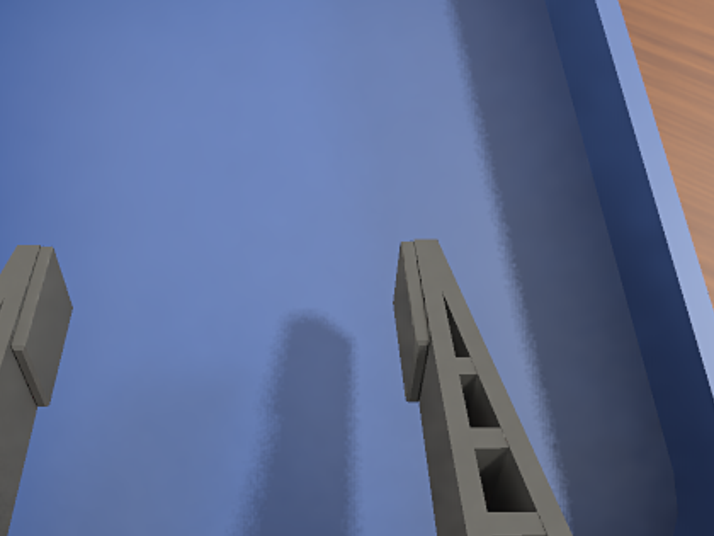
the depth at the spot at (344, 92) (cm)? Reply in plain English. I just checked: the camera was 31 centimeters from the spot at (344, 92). Seen from the camera, the spot at (344, 92) lies at a depth of 31 centimeters.
